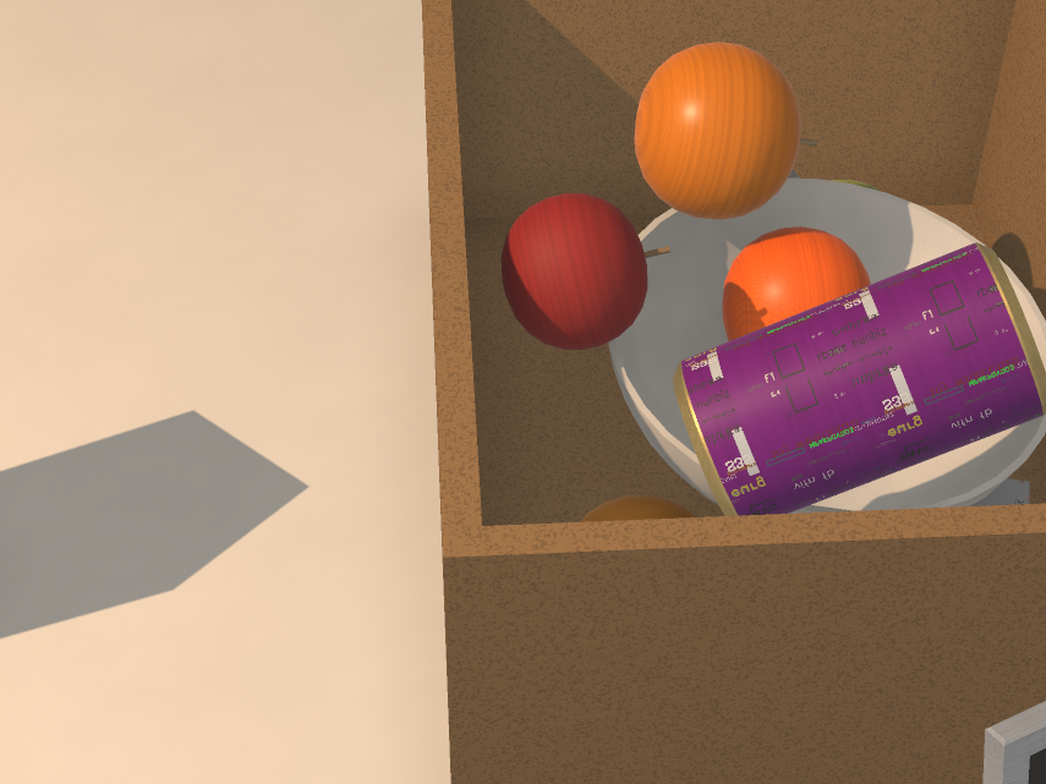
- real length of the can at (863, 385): 12.1 centimeters
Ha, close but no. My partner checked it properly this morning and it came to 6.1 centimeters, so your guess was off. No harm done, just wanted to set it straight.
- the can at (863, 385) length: 6.1 centimeters
